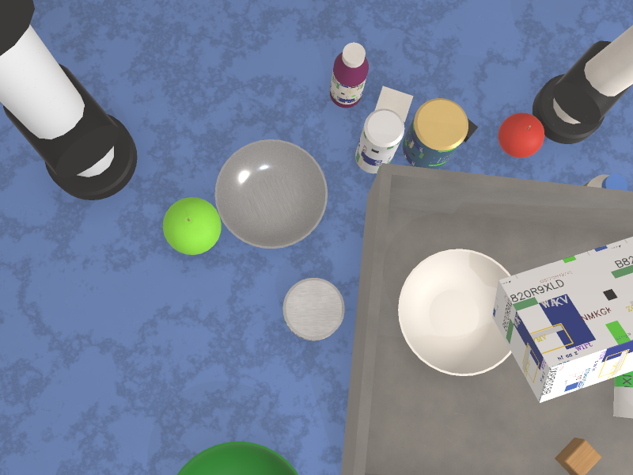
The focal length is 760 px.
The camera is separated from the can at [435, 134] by 102 centimeters.
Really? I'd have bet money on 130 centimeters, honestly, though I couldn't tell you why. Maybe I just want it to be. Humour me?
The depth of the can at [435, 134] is 102 centimeters.
